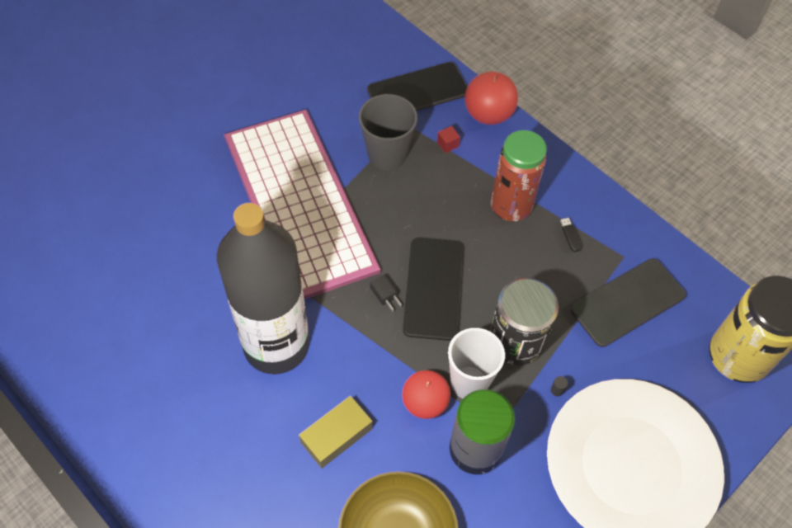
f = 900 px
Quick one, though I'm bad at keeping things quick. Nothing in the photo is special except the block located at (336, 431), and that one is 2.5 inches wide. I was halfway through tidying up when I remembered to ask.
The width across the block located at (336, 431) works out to 2.5 inches.
